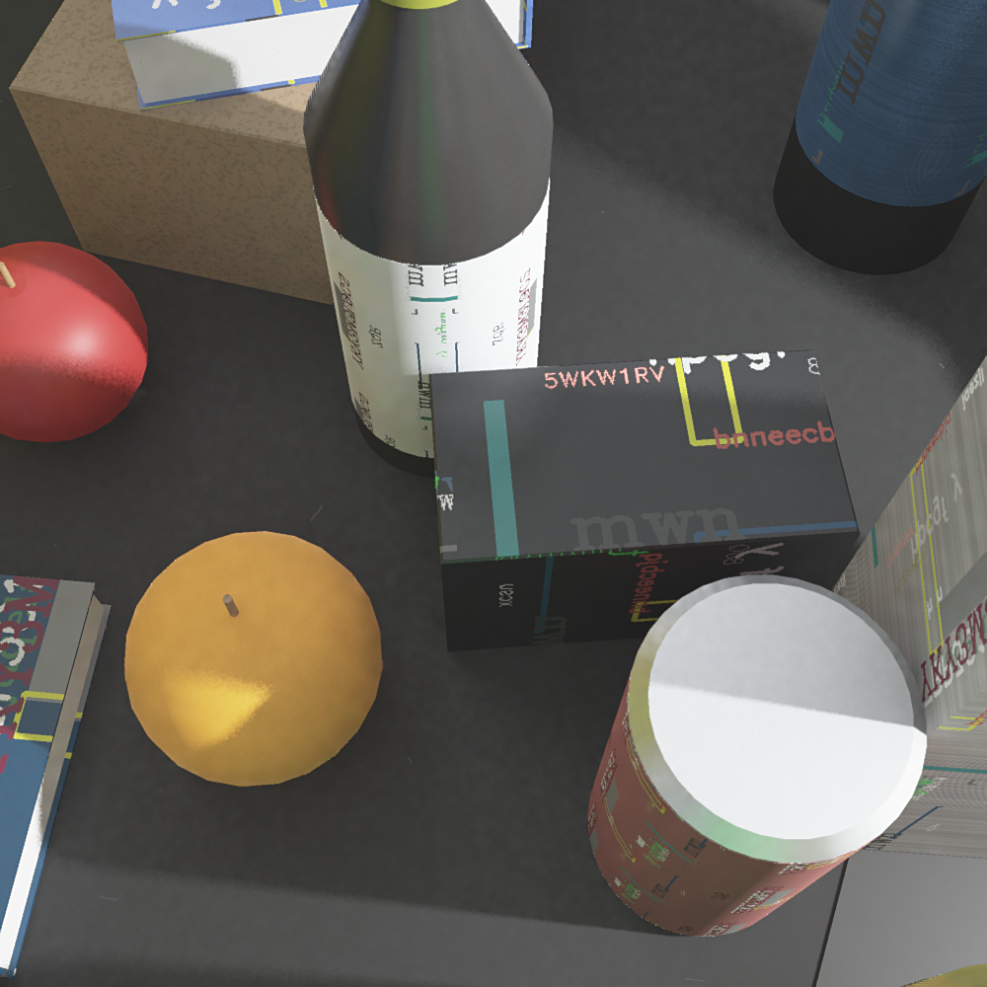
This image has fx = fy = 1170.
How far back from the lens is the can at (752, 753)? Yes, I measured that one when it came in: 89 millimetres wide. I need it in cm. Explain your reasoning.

Physical span = 8.9 cm (given)
Opposite edges: (653, 626), (827, 871)
Span in the image = √((827 - 653)² + (871 - 626)²) = 301 px
Depth = focal length × physical span / span in the image = 1170 × 8.9 / 301 = 34.6 cm
